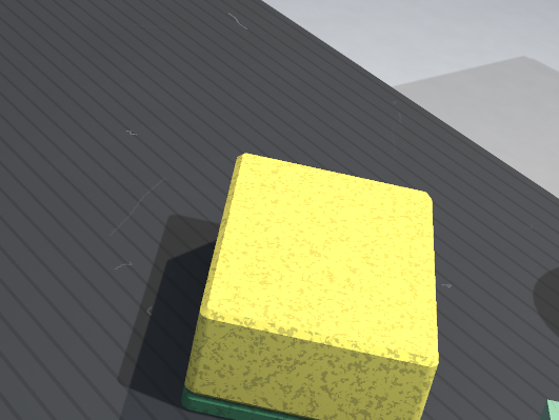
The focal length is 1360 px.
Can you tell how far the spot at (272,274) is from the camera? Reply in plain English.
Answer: The spot at (272,274) sits 16.9 inches from the camera.
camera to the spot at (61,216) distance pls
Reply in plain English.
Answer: The spot at (61,216) sits 20 inches from the camera.
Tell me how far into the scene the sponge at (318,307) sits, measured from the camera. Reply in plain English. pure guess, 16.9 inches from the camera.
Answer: The scene depth at the sponge at (318,307) is 16.4 inches.
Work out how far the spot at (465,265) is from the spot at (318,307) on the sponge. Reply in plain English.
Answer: In the real scene, the spot at (318,307) on the sponge and the spot at (465,265) are separated by 5.3 inches, point to point.
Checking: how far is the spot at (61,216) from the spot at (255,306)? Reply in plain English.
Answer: The vector from the spot at (61,216) to the spot at (255,306) has a length of 4.9 inches.
